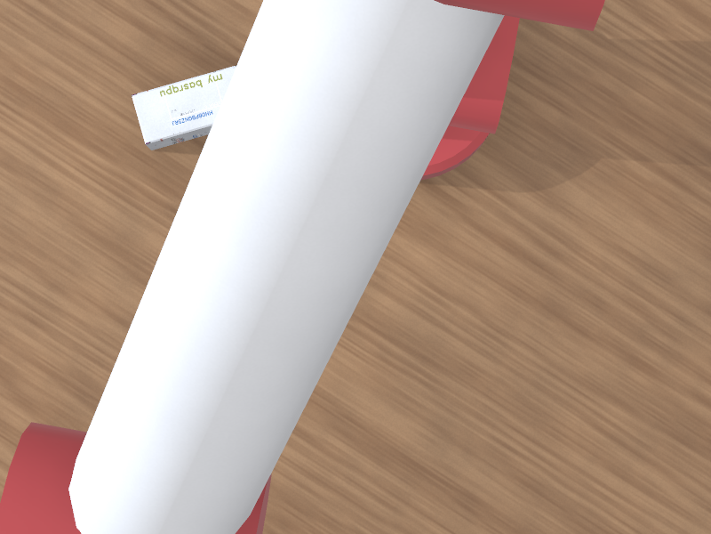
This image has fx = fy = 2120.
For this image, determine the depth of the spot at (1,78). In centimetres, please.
109.8

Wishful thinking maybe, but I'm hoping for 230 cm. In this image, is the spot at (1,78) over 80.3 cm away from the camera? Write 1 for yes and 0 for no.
1

